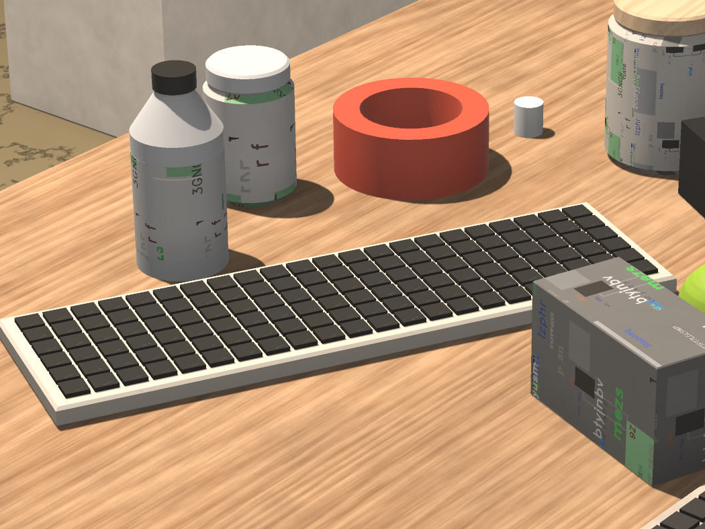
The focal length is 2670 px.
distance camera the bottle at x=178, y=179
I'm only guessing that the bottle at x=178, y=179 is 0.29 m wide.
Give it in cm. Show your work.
True size ≈ 6.3 cm
Endpoints: (132, 173), (225, 168)
Size in pixels = √((225 - 132)² + (173 - 168)²) = 93 px
Depth = focal length · true size / size in pixels = 2670 · 6.3 / 93 = 180.9 cm
